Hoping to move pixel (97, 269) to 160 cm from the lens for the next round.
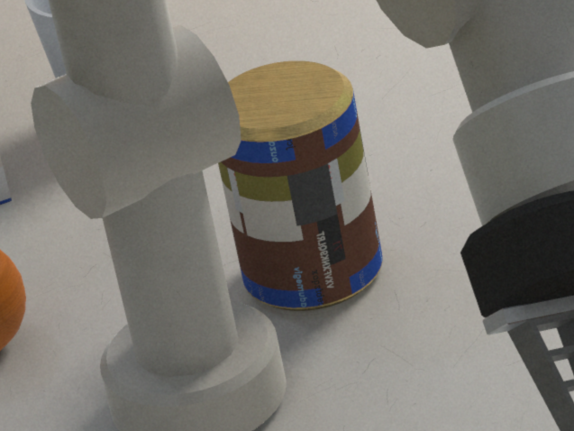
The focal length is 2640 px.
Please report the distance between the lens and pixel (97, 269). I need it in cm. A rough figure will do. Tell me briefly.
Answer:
142 cm.
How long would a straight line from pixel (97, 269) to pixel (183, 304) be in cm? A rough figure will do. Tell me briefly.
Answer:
Looks like 19 cm.
